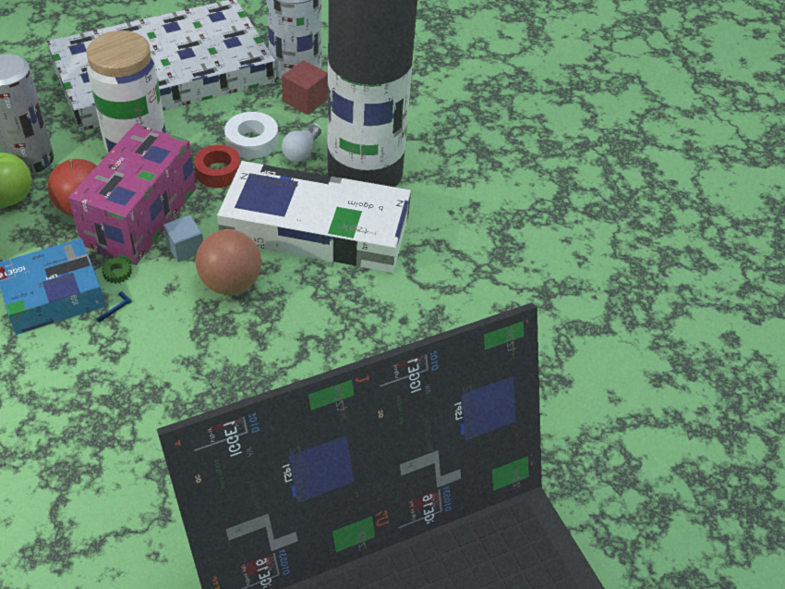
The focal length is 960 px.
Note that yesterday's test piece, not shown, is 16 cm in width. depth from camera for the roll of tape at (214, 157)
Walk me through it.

Actual span ≈ 4.9 cm
Edges: (195, 165), (238, 165)
Span in pixels = 238 - 195 = 43 px
Depth = focal length × actual span / span in pixels = 960 × 4.9 / 43 = 109.4 cm
